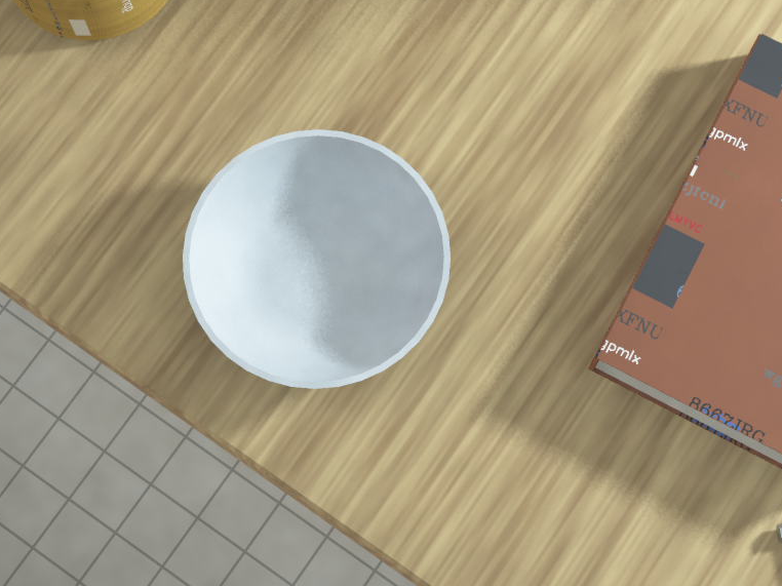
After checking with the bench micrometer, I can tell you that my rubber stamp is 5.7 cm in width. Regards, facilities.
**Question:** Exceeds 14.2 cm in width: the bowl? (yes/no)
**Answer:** No.

